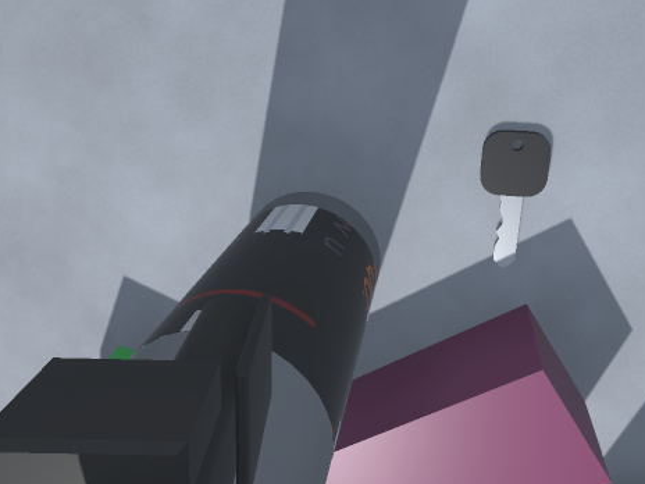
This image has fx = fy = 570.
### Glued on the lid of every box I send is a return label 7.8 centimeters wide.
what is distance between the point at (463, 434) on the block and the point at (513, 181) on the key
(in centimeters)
Looks like 9.2 centimeters.

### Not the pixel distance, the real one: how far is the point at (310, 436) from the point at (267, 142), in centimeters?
It comes to 12.5 centimeters.

